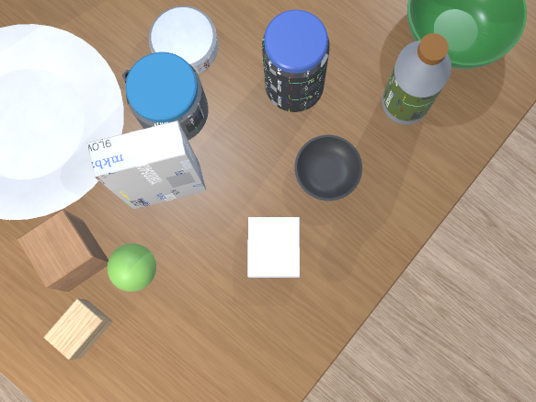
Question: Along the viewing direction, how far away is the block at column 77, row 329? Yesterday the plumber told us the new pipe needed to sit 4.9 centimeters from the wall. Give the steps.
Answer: True size ≈ 6.3 cm
Edge pixels: (59, 351), (97, 307)
Size in pixels = √((97 − 59)² + (351 − 307)²) = 58 px
Focal length ≈ 710 px
Depth = focal length × true size / size in pixels = 710 × 6.3 / 58 = 77.1 cm
